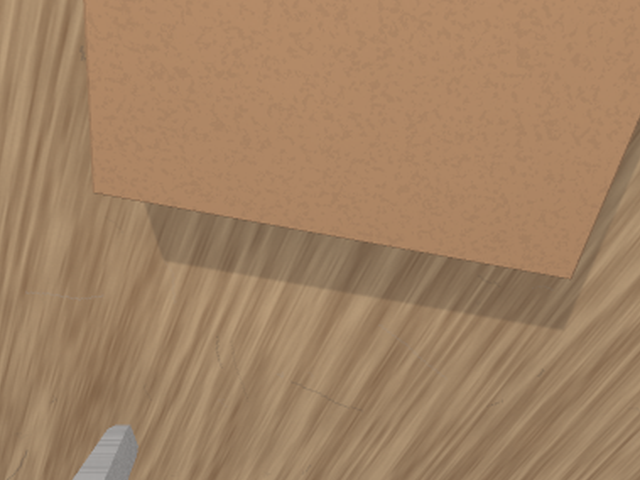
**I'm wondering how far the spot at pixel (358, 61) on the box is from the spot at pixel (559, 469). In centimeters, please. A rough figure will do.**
Roughly 16 cm.

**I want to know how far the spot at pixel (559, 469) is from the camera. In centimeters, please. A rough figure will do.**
Roughly 22 cm.

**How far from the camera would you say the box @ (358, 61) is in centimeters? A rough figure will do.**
Roughly 13 cm.

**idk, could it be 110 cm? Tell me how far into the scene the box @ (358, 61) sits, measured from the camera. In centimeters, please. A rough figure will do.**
Roughly 13 cm.

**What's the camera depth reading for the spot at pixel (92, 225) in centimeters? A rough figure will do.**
Roughly 19 cm.

